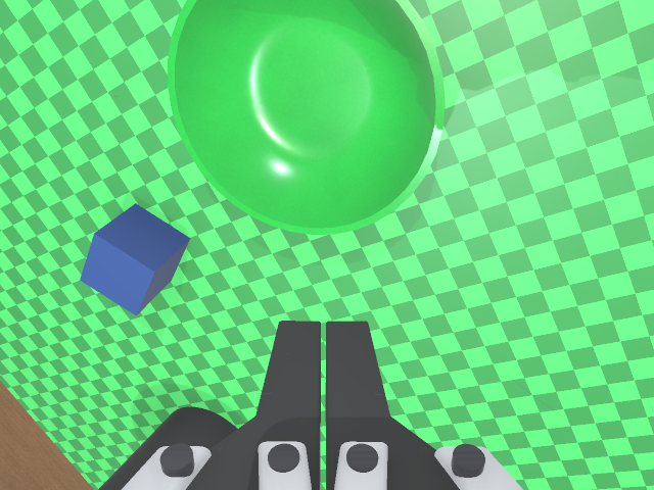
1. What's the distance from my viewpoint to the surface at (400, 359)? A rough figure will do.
In camera coordinates, the surface at (400, 359) has a depth of 28 cm.
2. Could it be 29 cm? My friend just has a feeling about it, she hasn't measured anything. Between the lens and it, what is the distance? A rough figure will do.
Relative to the camera, the surface at (400, 359) sits at a depth of 28 cm.
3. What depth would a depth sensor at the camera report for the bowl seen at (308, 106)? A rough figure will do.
Seen from the camera, the bowl seen at (308, 106) lies at a depth of 22 cm.
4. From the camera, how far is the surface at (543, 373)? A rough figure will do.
The range from the camera to the surface at (543, 373) is 25 cm.
